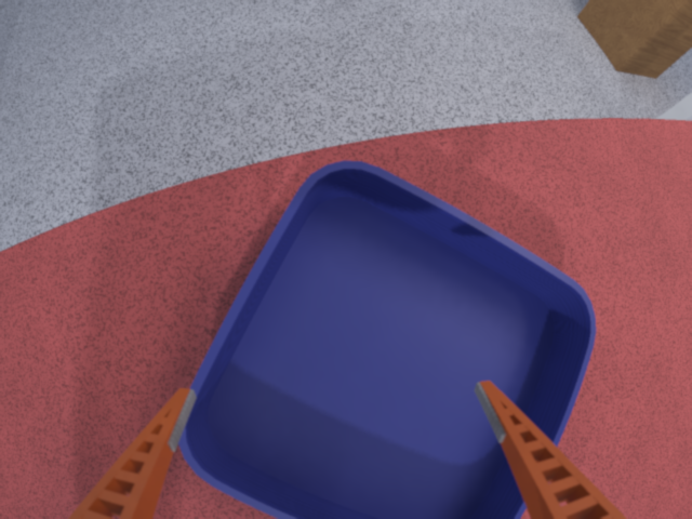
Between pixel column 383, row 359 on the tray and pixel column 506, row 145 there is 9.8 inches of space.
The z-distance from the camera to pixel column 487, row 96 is 63 inches.
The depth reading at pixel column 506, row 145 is 12.7 inches.
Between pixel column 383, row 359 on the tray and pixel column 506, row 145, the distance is 9.8 inches.
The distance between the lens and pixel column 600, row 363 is 11 inches.
